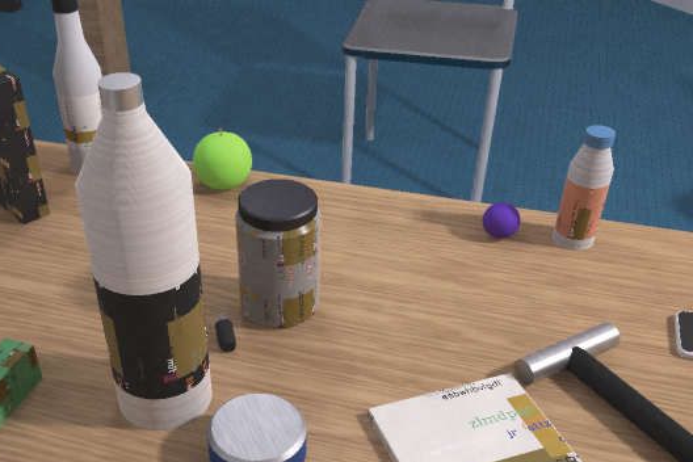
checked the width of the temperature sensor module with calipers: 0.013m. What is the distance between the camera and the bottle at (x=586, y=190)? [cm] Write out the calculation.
True size: about 4.5 cm
Opposite edges: (566, 182), (607, 193)
Apparent size = sqrt((607 - 566)^2 + (193 - 182)^2) = 42 px
Focal length: about 800 px
Distance from the camera = focal length * true size / apparent size = 800 * 4.5 / 42 = 85.7 cm
